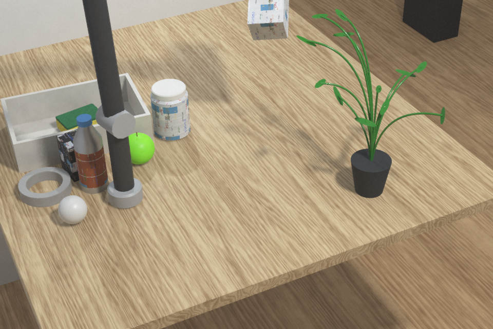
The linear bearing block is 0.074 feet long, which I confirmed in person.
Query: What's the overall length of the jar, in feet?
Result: 0.4
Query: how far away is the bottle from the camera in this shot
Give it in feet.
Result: 5.5
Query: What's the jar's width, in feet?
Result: 0.3
